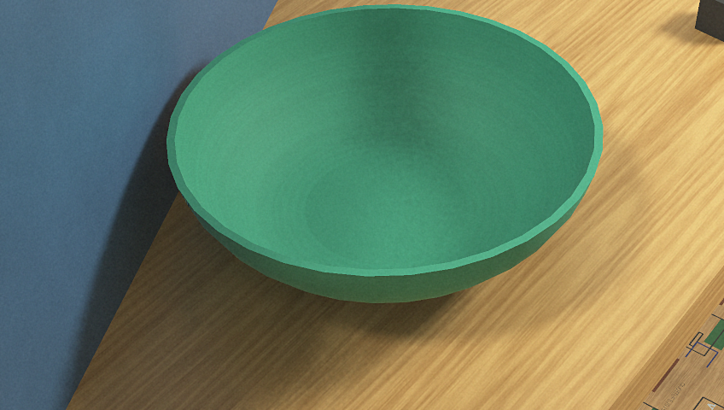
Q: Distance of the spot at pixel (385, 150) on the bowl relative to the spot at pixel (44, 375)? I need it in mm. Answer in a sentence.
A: The spot at pixel (385, 150) on the bowl and the spot at pixel (44, 375) are 173 mm apart.
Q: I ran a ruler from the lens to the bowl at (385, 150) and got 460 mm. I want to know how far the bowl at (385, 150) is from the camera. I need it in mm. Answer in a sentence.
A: The range from the camera to the bowl at (385, 150) is 460 mm.
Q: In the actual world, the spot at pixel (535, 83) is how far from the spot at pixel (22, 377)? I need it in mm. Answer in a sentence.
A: Measured point to point, the spot at pixel (535, 83) and the spot at pixel (22, 377) are 216 mm apart.
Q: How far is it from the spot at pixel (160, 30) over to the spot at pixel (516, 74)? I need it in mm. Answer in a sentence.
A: In the real scene, the spot at pixel (160, 30) and the spot at pixel (516, 74) are separated by 136 mm, point to point.
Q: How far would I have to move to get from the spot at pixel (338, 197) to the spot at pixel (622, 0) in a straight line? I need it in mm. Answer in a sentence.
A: A string stretched from the spot at pixel (338, 197) to the spot at pixel (622, 0) would measure 189 mm.
